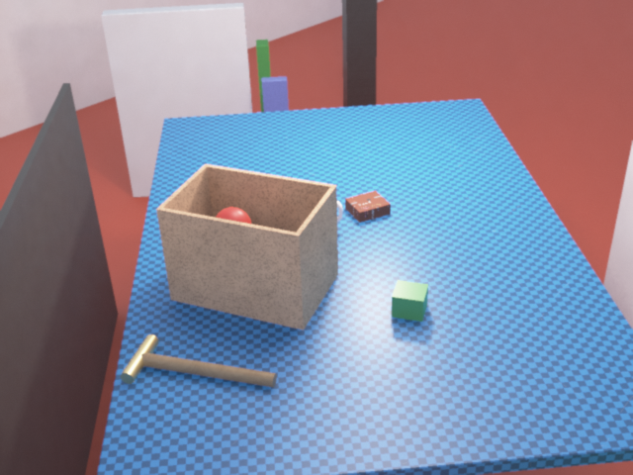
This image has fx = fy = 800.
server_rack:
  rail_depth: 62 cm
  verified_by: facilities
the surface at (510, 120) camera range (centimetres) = 413
